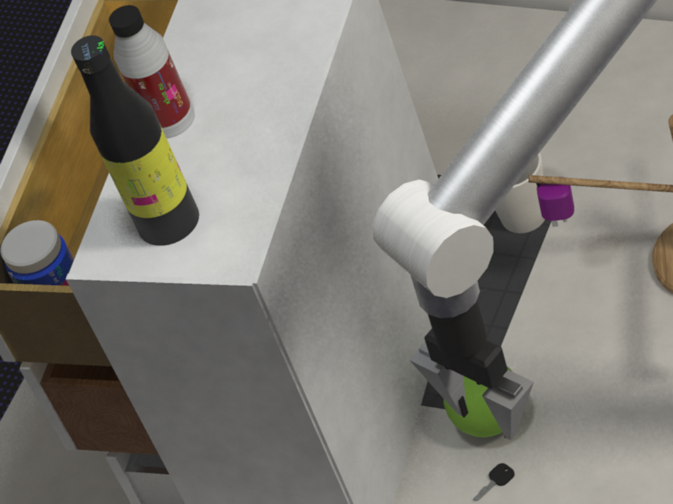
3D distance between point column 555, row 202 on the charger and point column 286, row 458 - 1.4 ft
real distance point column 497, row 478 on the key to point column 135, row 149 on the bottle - 2 ft
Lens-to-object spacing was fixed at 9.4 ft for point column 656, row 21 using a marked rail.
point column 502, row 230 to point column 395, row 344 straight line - 0.9 ft
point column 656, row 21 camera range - 9.4 ft
